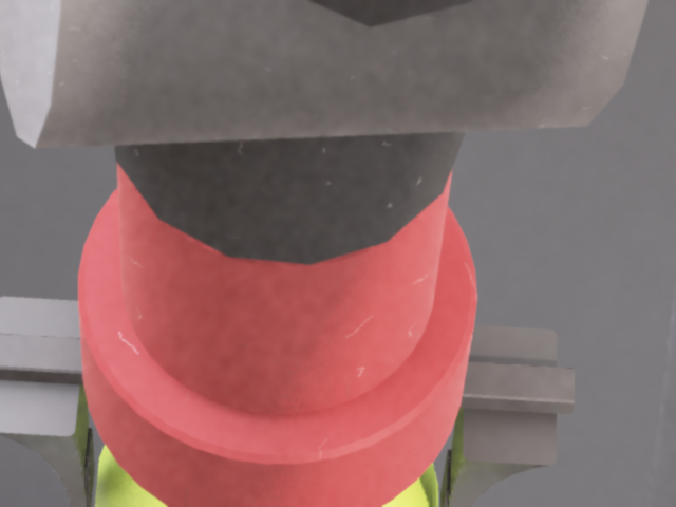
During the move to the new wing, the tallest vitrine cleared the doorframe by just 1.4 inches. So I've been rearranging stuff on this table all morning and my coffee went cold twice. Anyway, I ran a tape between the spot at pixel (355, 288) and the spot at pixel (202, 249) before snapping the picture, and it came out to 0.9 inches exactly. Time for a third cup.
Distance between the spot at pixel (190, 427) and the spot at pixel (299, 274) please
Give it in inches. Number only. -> 1.8
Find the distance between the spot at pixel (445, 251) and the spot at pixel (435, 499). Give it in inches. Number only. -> 3
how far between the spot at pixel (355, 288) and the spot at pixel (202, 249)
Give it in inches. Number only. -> 0.9
